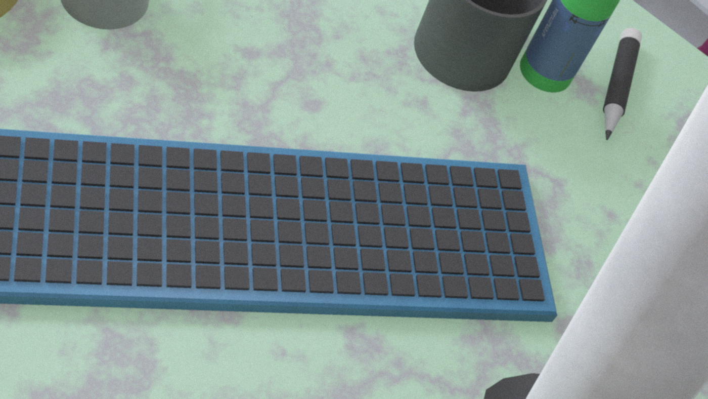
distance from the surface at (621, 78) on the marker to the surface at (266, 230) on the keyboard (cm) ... 34.6
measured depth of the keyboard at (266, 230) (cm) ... 79.5
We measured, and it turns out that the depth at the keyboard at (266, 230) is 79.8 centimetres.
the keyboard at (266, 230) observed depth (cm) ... 79.8
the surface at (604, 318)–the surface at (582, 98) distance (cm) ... 50.4
